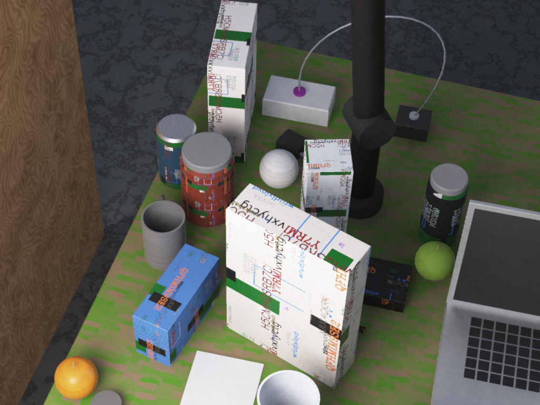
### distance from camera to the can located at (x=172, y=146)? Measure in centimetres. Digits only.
180

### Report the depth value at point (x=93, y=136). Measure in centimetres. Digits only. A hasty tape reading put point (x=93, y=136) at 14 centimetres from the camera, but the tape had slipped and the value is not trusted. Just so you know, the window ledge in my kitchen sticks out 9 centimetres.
300

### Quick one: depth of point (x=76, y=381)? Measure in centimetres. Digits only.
158

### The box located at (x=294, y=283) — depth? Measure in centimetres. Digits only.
152

